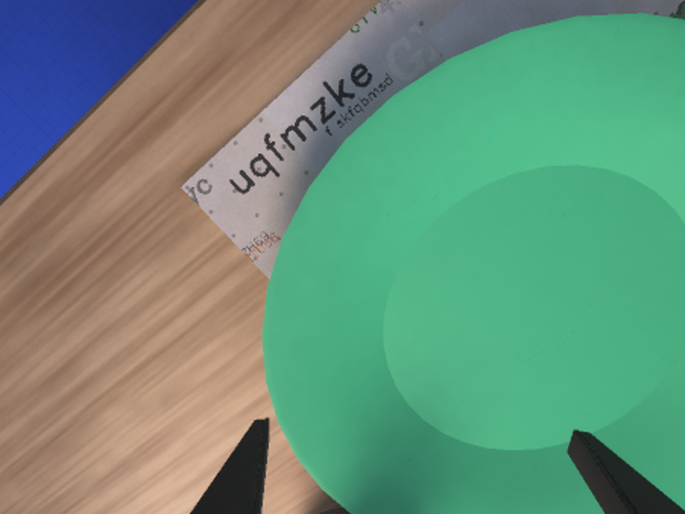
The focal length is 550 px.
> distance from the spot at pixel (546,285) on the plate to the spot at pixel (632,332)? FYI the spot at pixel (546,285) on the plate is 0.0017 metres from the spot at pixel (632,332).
That 0.0017 metres doesn't fit this picture. I'd estimate 0.043 metres.
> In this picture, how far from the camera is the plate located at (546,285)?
0.21 metres
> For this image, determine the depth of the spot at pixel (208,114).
0.185 metres
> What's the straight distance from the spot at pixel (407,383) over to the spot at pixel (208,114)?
0.128 metres
